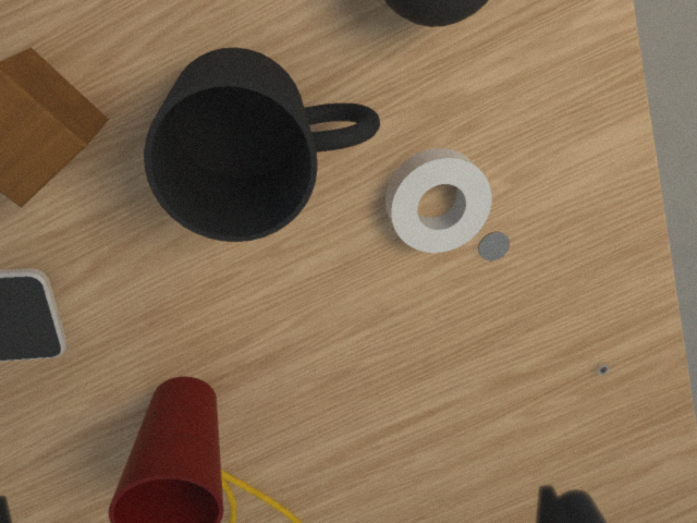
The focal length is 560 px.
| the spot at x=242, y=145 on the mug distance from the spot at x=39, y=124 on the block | 107 millimeters. |
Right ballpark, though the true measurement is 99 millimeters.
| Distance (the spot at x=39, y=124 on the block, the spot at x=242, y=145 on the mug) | 99 millimeters. |
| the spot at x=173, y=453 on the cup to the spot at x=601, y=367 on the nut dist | 320 millimeters. |
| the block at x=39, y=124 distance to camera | 246 millimeters. |
